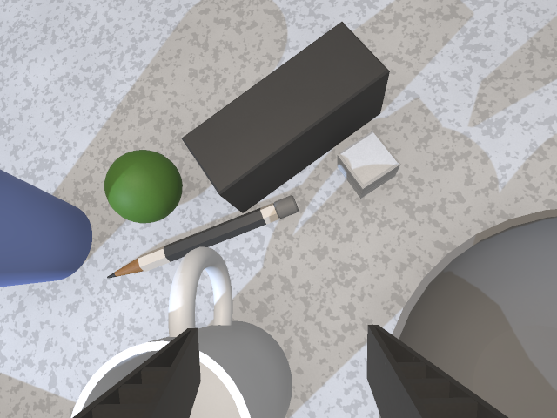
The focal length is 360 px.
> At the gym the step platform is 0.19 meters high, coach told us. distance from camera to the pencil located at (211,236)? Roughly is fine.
It's 0.21 meters away.
